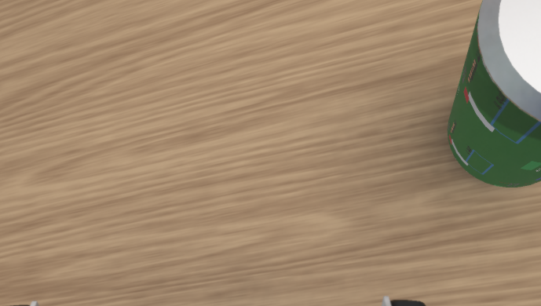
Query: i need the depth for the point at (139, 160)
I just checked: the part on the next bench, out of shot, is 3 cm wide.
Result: 28.9 cm
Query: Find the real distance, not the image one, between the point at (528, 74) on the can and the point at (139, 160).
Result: 22.7 cm
